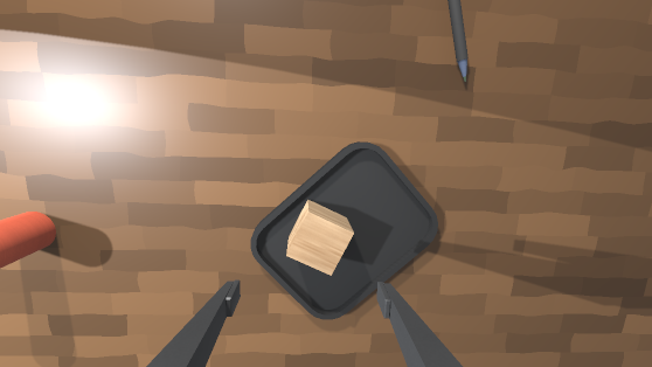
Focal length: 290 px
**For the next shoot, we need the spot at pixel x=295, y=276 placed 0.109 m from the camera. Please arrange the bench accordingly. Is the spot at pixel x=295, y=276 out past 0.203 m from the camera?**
Yes.

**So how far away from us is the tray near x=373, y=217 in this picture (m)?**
0.249

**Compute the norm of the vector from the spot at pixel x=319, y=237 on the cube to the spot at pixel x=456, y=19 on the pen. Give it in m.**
0.192

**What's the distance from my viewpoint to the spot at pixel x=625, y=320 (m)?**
0.293

